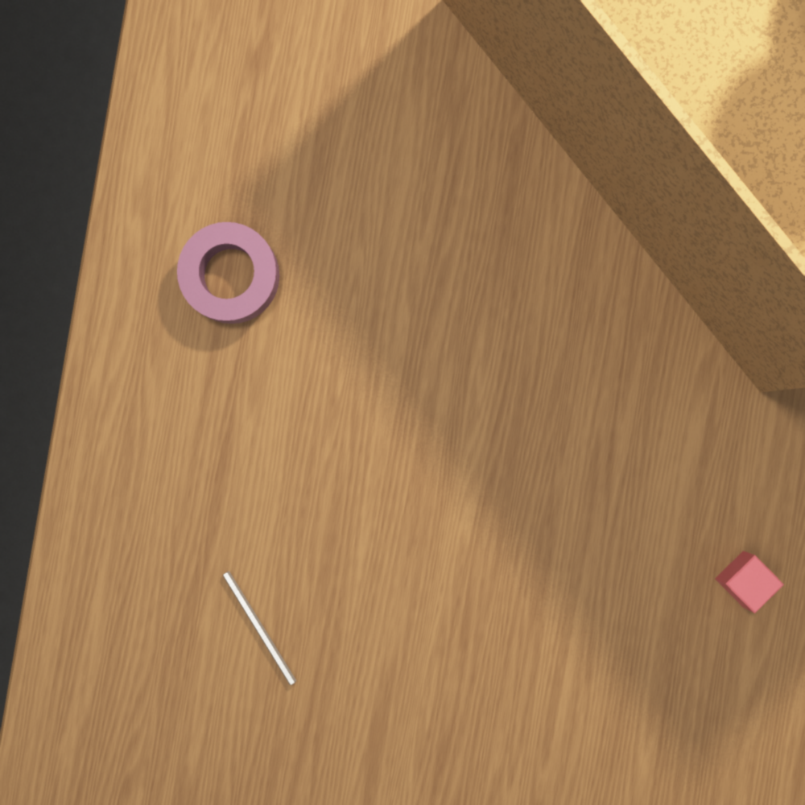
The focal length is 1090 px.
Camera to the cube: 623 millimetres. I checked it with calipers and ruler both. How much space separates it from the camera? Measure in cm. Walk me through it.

Distance from the camera = 62.3 cm, as given
No estimate is needed, so the answer is 62.3 cm.
